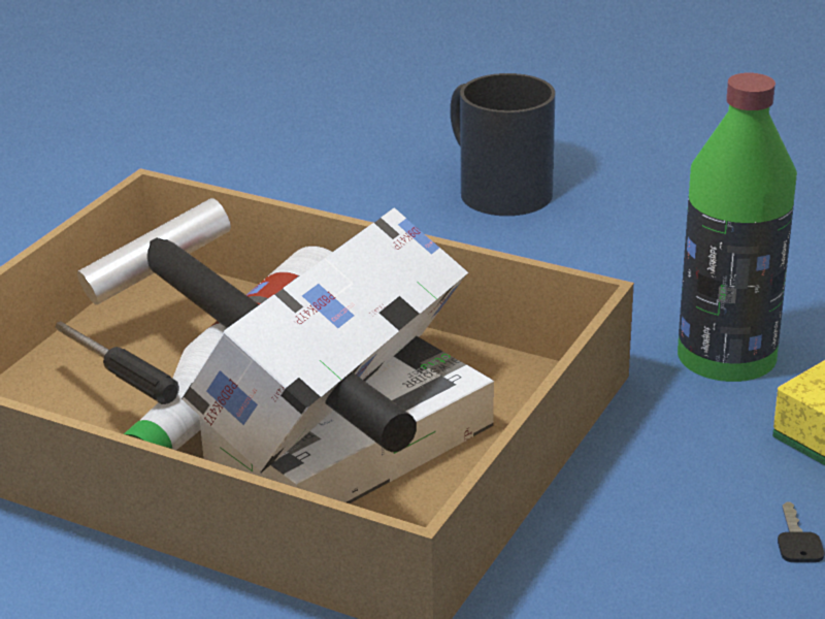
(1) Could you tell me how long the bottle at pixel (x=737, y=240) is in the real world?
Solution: 21.3 cm.
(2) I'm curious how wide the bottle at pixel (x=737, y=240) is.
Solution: 6.7 cm.
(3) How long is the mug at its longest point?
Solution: 11.8 cm.
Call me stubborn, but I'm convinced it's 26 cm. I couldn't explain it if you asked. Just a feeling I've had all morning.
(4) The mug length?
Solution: 11.8 cm.
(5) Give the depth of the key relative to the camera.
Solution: 102.5 cm.
